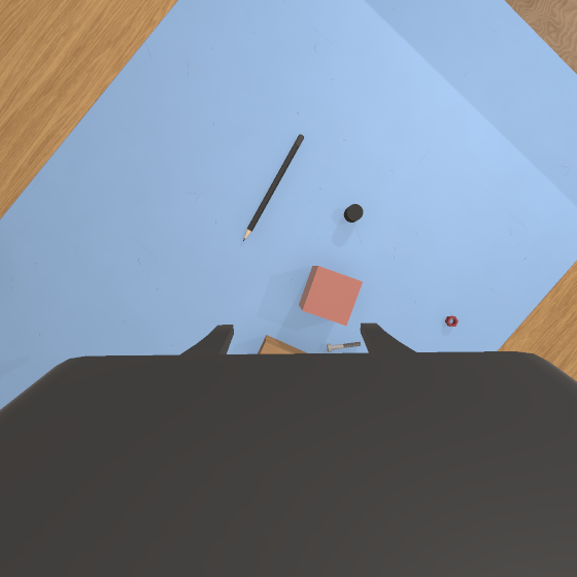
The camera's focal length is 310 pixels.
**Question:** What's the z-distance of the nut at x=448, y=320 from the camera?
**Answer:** ~40.2 cm.

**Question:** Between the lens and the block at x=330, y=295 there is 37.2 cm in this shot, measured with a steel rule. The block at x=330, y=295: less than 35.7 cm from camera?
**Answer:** No.

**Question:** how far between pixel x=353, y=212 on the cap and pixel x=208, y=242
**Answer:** ~19.8 cm.

